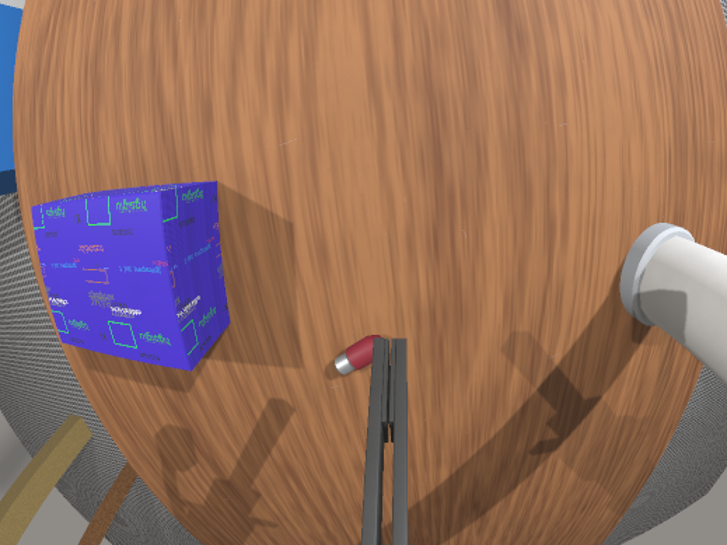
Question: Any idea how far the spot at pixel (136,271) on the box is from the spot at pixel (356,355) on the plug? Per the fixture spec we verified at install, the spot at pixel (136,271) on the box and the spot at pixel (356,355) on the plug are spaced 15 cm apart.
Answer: 15 cm

